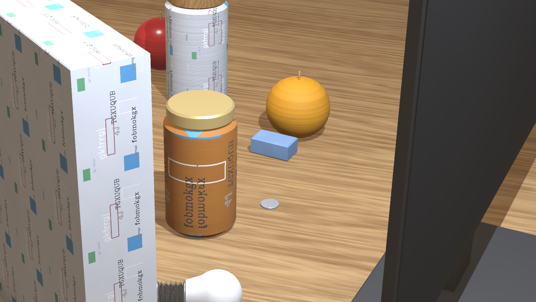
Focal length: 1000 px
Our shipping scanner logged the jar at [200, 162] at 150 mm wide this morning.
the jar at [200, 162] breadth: 150 mm
